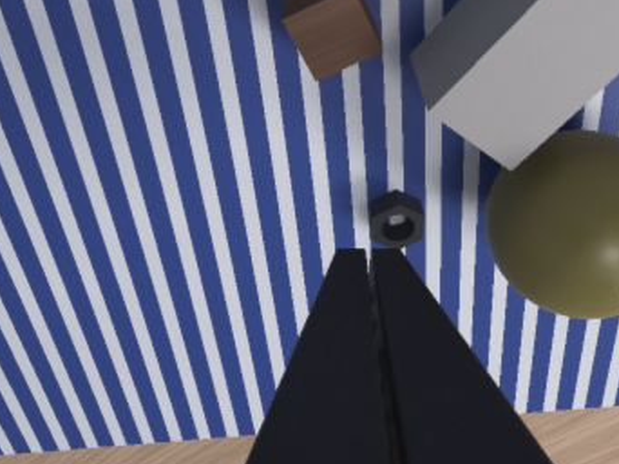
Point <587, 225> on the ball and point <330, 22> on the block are 3.8 inches apart.
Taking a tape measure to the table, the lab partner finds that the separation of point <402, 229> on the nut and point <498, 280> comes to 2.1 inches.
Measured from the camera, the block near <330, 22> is 7.9 inches away.
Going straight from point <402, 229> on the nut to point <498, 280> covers 2.1 inches.
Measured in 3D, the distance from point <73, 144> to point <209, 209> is 2.2 inches.
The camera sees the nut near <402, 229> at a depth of 10.8 inches.
